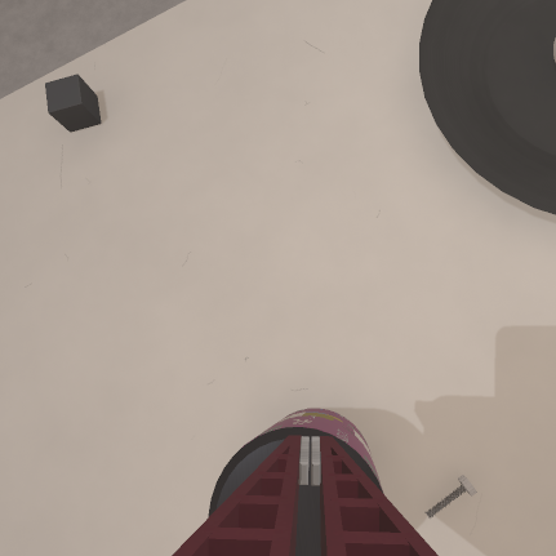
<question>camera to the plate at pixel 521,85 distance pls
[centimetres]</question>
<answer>29.8 centimetres</answer>
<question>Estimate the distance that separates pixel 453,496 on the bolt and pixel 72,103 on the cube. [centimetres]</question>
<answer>38.4 centimetres</answer>
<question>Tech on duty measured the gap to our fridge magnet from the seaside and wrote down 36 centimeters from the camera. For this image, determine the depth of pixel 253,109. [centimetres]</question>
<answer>33.5 centimetres</answer>
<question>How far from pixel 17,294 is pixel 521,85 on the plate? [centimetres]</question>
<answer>41.3 centimetres</answer>
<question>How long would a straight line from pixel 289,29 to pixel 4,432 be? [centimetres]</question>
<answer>38 centimetres</answer>
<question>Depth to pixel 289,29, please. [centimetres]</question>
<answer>34.7 centimetres</answer>
